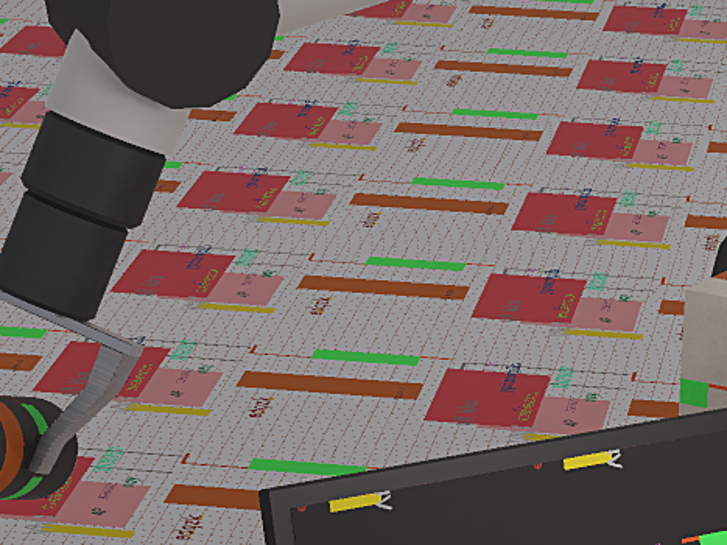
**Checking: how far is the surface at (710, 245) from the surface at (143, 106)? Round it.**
1m

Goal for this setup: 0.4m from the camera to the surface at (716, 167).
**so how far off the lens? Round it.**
3.3m

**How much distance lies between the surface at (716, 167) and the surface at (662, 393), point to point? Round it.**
0.6m

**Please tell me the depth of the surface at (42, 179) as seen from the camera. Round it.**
2.2m

